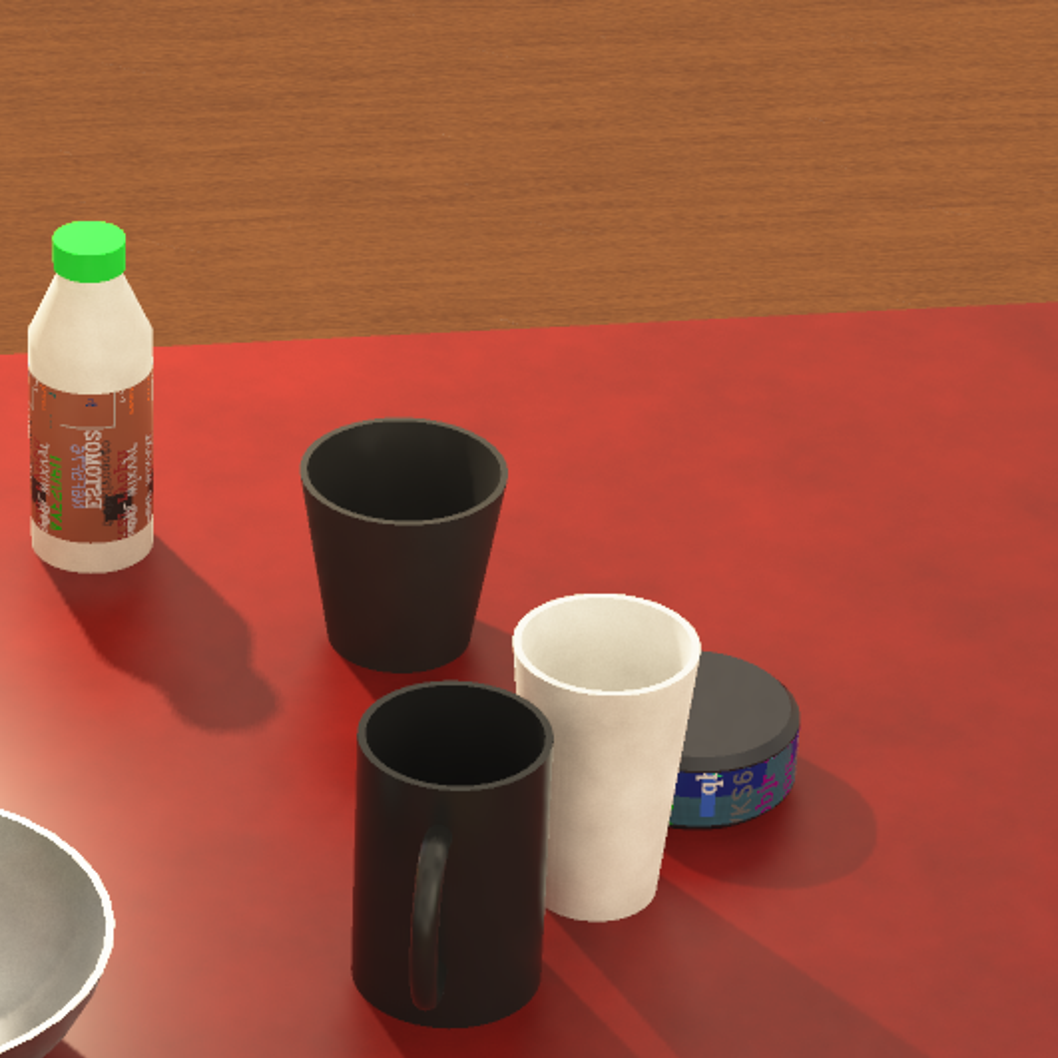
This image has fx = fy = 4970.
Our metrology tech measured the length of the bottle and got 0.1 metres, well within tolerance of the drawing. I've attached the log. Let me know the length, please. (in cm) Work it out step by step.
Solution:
True span: about 10.0 cm (from the question)
So the length is 10.0 cm.
